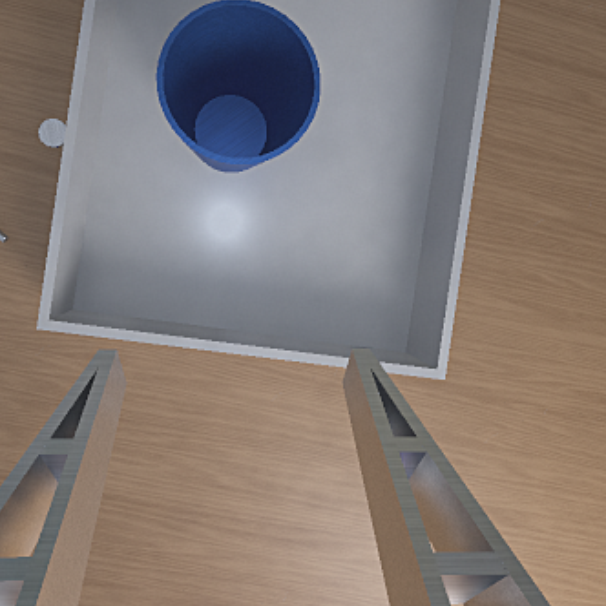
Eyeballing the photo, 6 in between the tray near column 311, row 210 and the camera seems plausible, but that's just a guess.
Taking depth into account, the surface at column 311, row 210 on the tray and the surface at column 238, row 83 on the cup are 4 in apart.
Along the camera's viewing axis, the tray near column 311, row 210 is 11 in out.
